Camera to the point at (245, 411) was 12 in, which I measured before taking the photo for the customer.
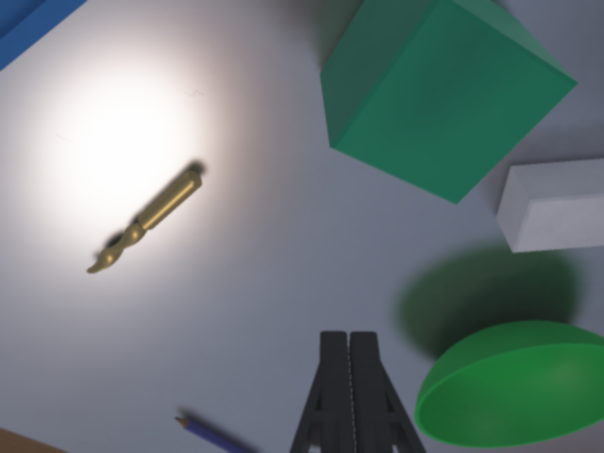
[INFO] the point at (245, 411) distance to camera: 12 in
